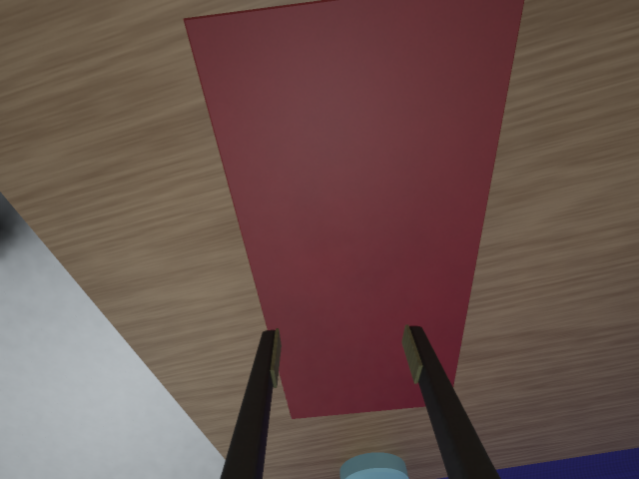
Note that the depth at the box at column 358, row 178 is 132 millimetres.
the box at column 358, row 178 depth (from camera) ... 132 millimetres
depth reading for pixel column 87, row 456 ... 1842 millimetres
